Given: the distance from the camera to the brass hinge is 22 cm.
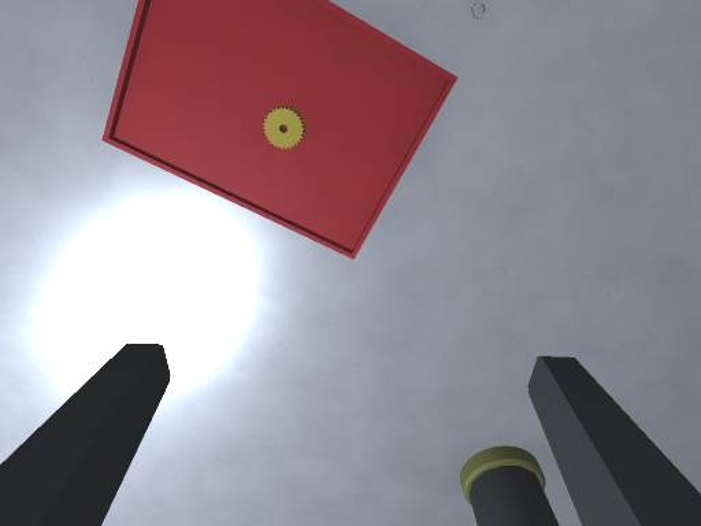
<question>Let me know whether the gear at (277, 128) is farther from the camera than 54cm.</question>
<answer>Nope.</answer>
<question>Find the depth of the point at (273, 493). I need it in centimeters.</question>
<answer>50.2</answer>
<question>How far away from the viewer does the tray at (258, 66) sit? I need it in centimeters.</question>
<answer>30.6</answer>
